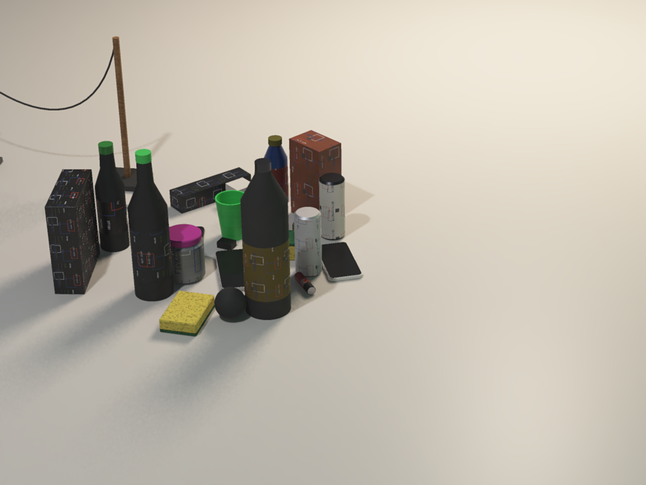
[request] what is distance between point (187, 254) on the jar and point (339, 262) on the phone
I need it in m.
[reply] roughly 0.31 m
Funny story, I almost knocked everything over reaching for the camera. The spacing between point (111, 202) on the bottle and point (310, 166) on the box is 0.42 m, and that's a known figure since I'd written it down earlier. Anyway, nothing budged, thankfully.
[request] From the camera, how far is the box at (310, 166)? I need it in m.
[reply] 3.05 m from the camera.
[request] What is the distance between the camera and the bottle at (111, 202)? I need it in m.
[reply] 2.96 m.
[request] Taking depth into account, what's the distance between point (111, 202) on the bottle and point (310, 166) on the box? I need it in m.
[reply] I'll go with the given 0.42 m.
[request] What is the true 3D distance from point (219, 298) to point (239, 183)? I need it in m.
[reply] Straight line: 0.49 m.
